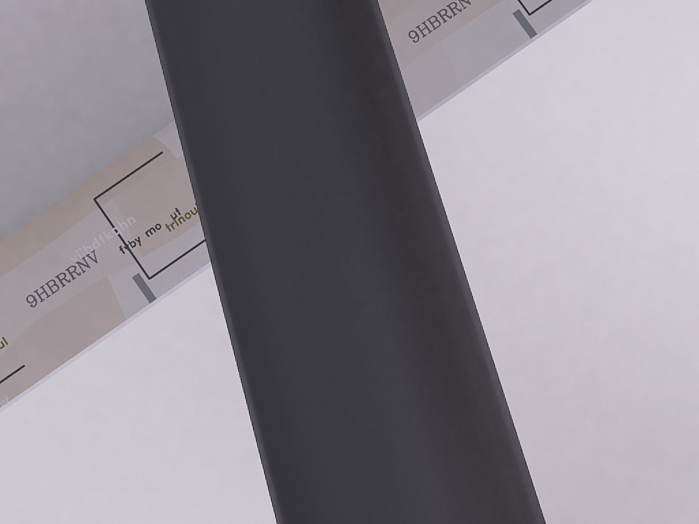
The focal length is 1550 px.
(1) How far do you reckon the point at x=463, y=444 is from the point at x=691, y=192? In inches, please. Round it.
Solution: 11 in
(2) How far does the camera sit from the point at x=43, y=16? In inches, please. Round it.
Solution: 38 in
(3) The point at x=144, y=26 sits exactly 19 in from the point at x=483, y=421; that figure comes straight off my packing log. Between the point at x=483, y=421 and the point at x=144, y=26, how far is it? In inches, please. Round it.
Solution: 19 in
